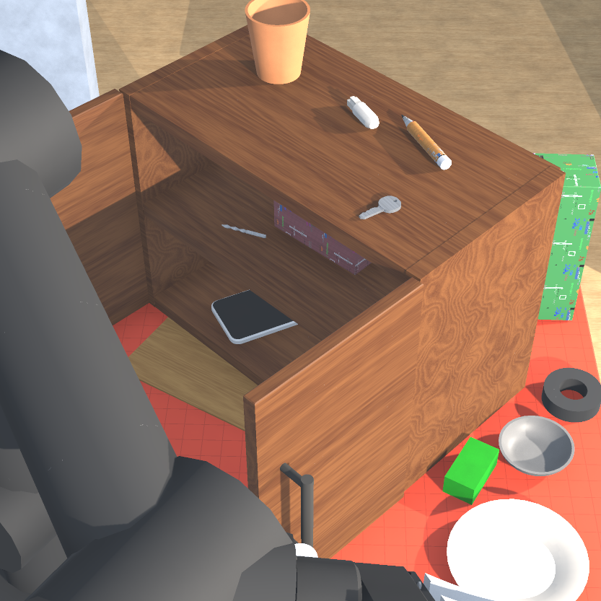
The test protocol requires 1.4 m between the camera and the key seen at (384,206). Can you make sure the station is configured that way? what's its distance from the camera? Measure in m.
1.1 m

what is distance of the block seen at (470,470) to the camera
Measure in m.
1.24 m

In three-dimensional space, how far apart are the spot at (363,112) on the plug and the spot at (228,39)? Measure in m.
0.22 m

